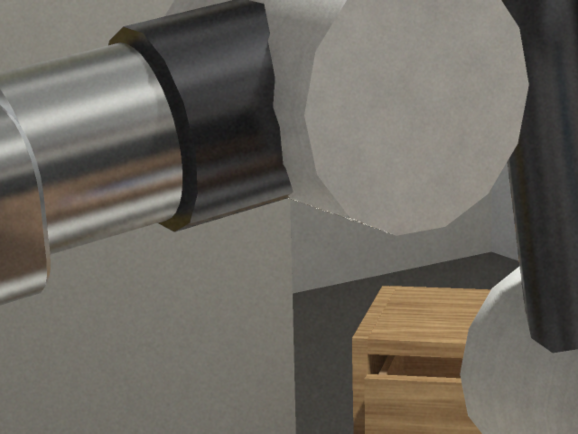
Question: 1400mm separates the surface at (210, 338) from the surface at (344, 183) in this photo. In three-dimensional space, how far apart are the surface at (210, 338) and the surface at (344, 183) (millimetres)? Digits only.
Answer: 1400

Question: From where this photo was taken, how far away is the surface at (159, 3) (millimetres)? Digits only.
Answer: 1861

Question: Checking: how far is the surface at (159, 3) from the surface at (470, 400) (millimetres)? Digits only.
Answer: 1141

